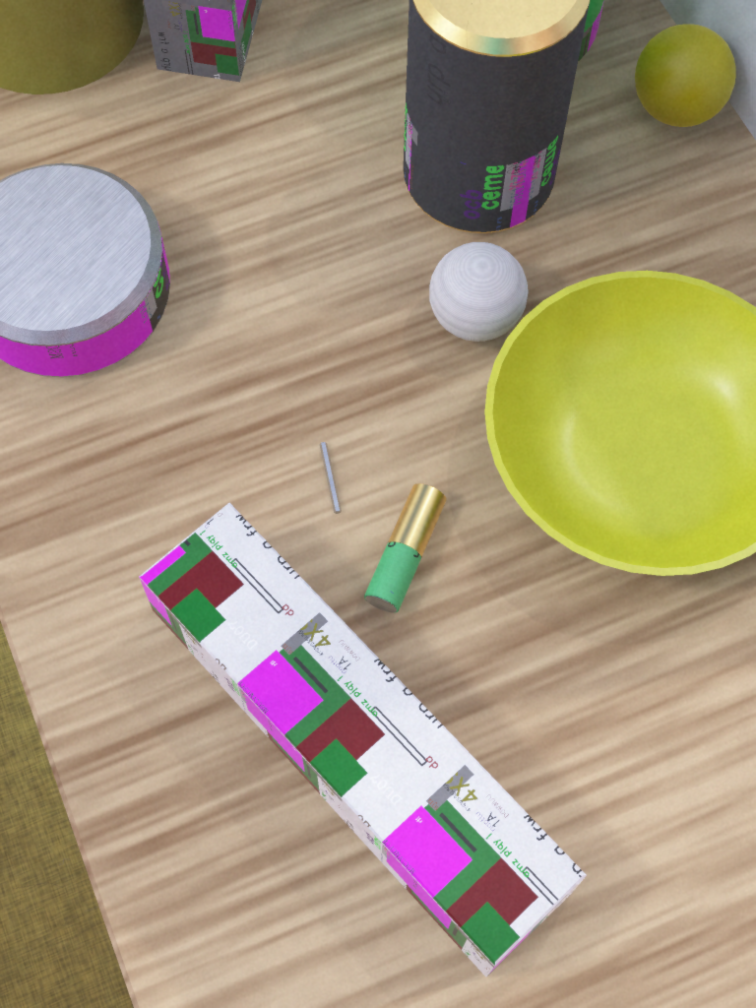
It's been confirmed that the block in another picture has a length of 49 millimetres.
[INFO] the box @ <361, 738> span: 183 millimetres.
